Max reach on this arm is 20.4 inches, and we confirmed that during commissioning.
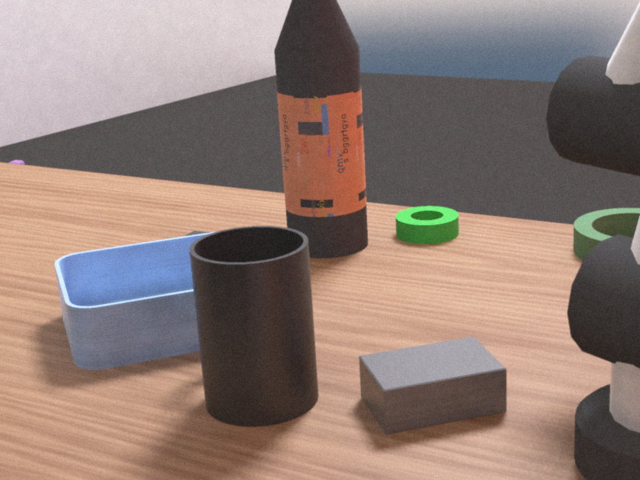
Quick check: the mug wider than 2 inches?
Yes
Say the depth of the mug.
25.2 inches
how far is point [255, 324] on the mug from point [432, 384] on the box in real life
4.5 inches
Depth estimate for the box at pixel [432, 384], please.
25.5 inches
